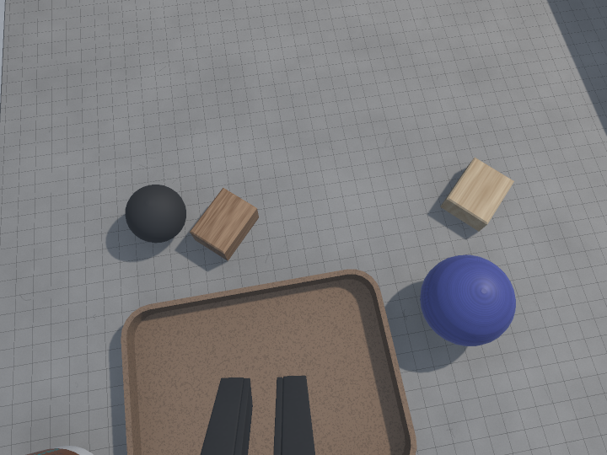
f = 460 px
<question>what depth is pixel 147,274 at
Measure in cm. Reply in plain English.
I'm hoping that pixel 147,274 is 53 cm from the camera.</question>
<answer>The scene depth at pixel 147,274 is 34.4 cm.</answer>
